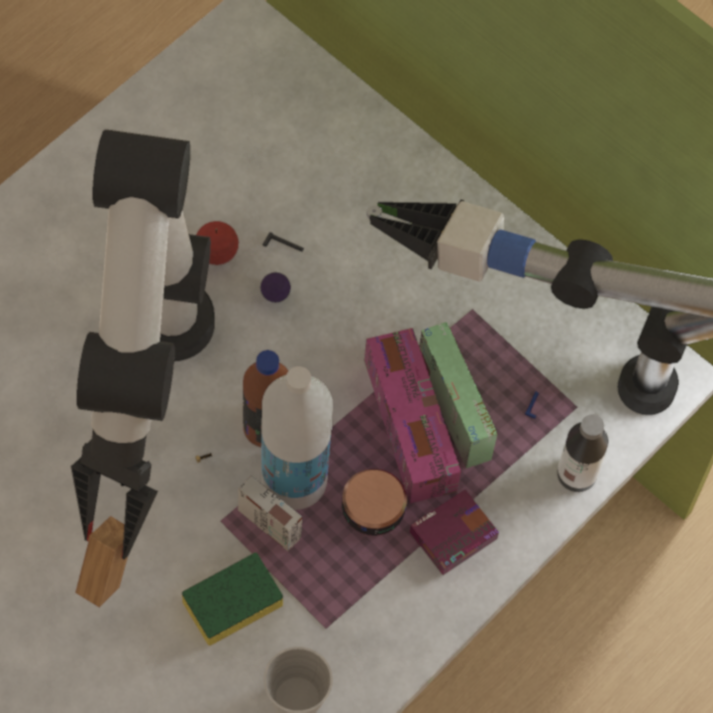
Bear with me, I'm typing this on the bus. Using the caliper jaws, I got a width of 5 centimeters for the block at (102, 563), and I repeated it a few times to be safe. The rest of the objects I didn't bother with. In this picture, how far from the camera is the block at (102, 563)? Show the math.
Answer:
Actual size: about 5.0 cm (as stated)
Endpoints: (84, 556), (125, 567)
Size in the image = sqrt((125 - 84)^2 + (567 - 556)^2) = 42 px
Focal length: about 2310 px
Depth = focal length * actual size / size in the image = 2310 * 5.0 / 42 = 275.0 cm
